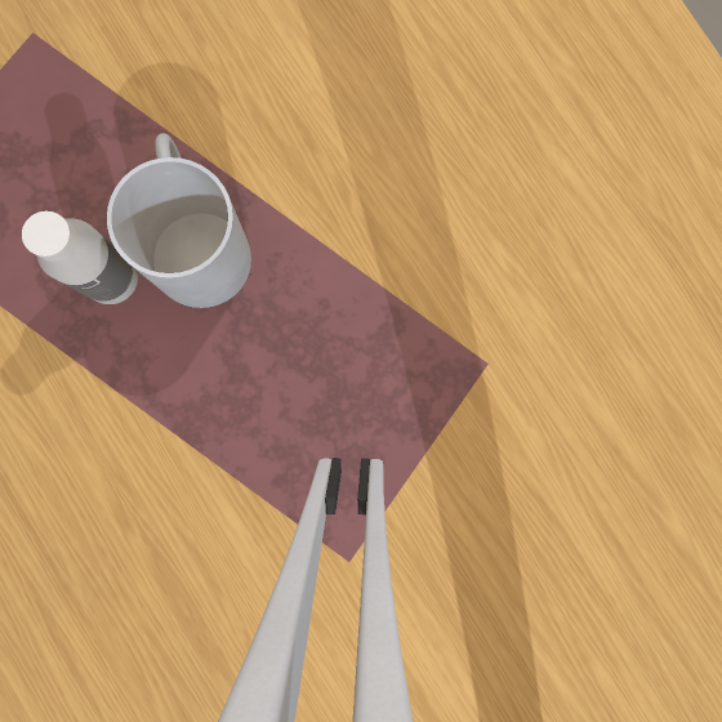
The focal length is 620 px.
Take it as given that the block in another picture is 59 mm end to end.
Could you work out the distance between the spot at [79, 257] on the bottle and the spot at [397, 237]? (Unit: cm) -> 25.5 centimeters
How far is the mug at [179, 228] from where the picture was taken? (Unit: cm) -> 52.1 centimeters
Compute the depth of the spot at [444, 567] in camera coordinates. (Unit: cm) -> 51 centimeters
